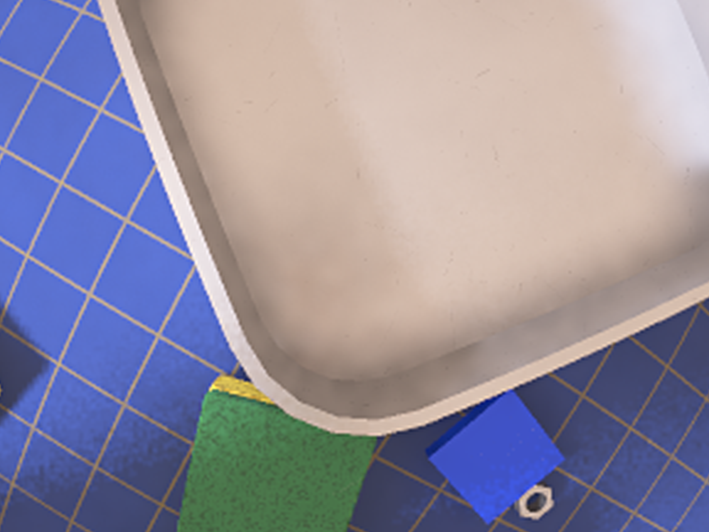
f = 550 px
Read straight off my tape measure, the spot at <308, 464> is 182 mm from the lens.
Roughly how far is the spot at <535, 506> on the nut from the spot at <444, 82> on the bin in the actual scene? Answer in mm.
179

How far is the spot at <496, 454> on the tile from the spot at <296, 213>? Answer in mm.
122

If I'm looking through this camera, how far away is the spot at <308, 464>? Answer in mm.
182

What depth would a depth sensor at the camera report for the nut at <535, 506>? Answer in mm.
213

